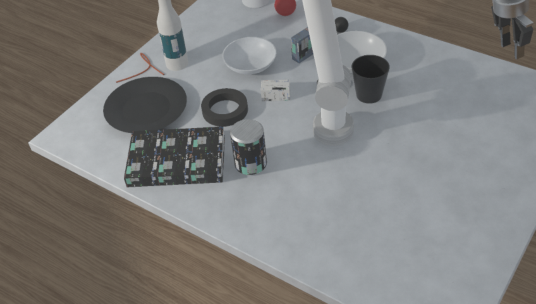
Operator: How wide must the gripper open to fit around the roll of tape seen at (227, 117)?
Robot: The width of the roll of tape seen at (227, 117) is 0.11 meters.
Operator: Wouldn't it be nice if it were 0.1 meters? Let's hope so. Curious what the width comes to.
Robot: Width-wise, the roll of tape seen at (227, 117) comes in at 0.11 meters.
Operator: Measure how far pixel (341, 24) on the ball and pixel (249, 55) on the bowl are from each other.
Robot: A string stretched from pixel (341, 24) on the ball to pixel (249, 55) on the bowl would measure 0.26 meters.
